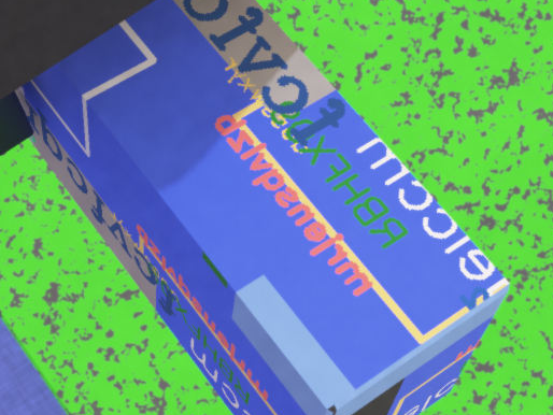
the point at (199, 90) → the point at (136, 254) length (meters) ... 0.04
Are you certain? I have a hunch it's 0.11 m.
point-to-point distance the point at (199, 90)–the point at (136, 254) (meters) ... 0.04
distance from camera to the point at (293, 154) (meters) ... 0.225
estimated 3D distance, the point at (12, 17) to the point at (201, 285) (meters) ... 0.063
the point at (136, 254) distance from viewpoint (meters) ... 0.252
